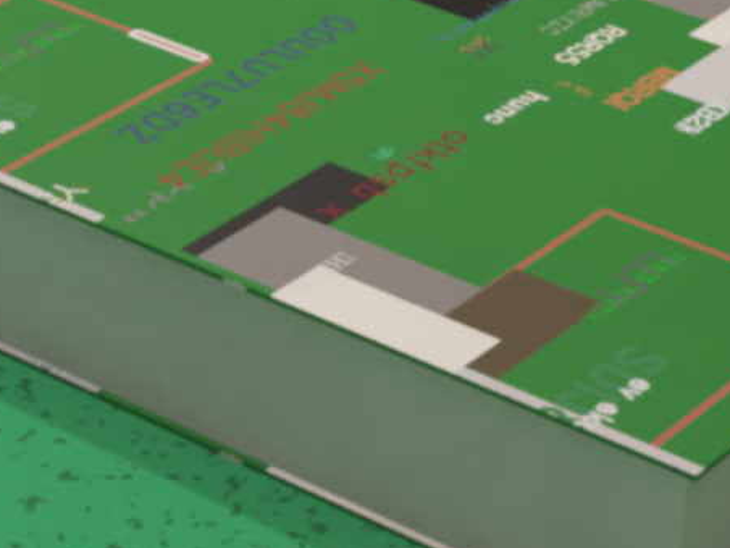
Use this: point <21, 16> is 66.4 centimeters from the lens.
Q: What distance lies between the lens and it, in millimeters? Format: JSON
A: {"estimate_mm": 664}
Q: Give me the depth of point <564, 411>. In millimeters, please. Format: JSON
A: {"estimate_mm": 547}
